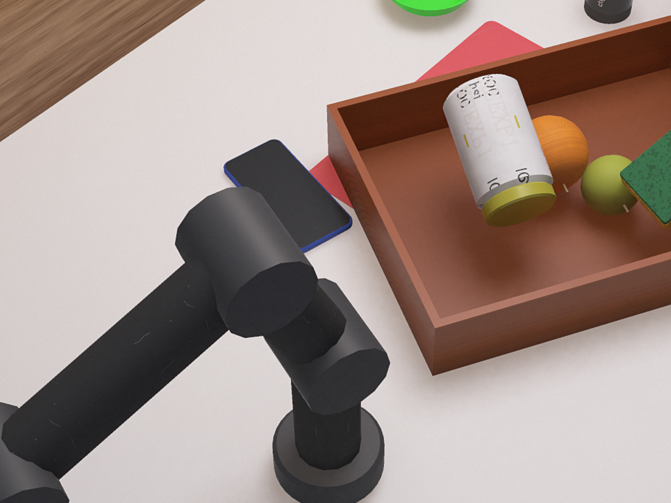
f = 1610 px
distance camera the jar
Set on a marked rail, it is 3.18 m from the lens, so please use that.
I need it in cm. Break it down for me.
Depth ≈ 318.0 cm (your figure)
So the depth is 318.0 cm.
